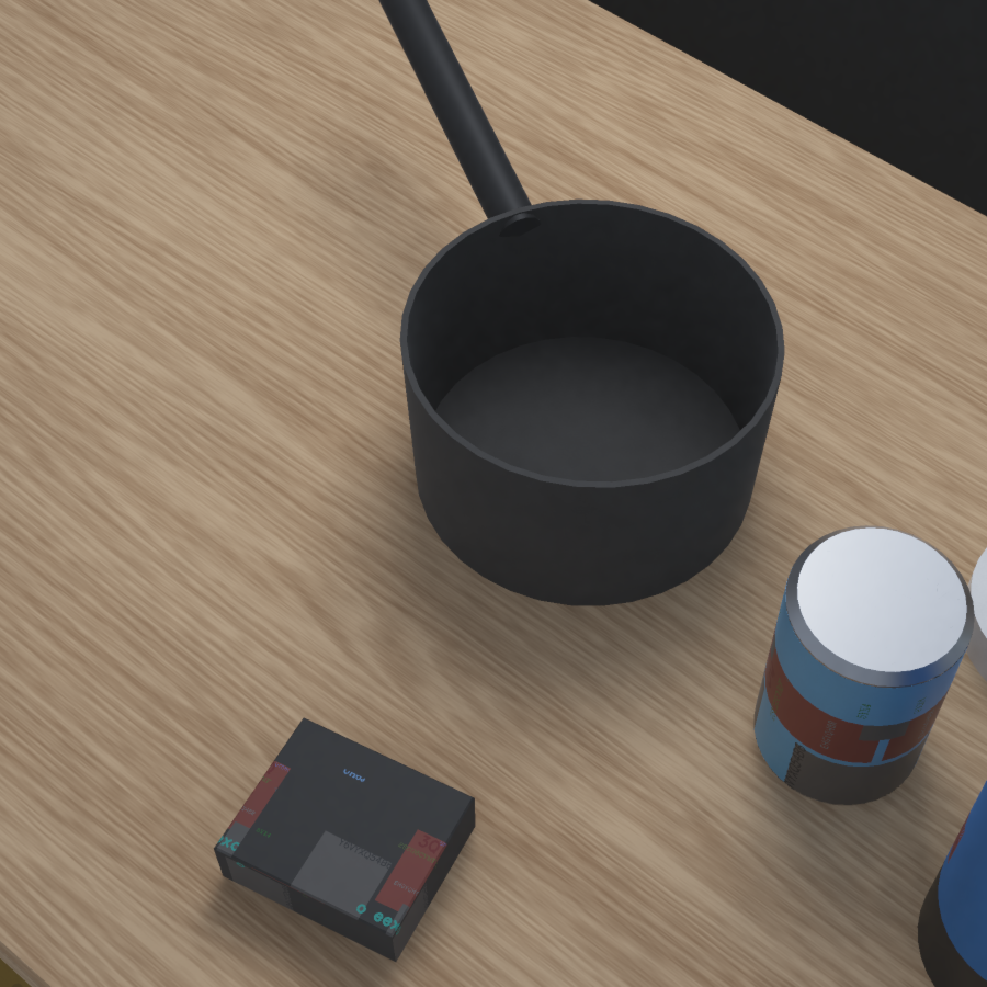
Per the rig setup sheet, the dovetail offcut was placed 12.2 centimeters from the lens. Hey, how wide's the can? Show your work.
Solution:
Depth ≈ 63.5 cm
Edges: (774, 632), (943, 699)
Span in the image = √((943 - 774)² + (699 - 632)²) = 182 px
Focal length ≈ 1630 px
Real span = depth × span in the image / focal length = 63.5 × 182 / 1630 = 7.1 cm
